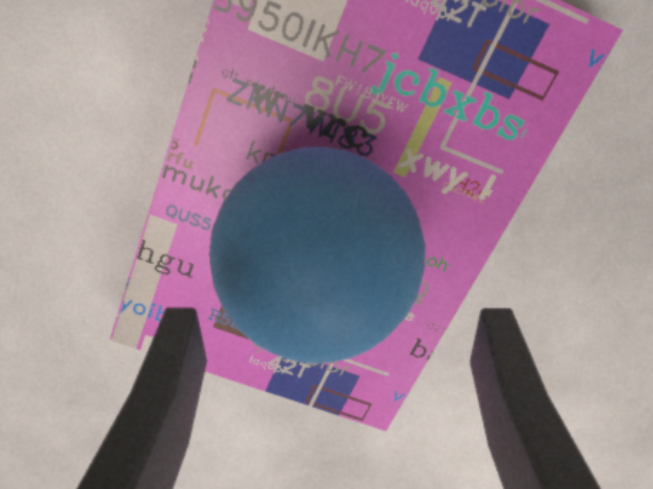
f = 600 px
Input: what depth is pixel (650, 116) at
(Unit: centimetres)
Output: 21.8 cm
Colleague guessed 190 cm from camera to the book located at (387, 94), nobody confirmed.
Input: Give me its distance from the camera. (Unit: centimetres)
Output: 19.8 cm
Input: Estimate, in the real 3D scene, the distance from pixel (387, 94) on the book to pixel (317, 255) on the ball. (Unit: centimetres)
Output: 7.3 cm
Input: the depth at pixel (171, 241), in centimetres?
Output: 22.3 cm
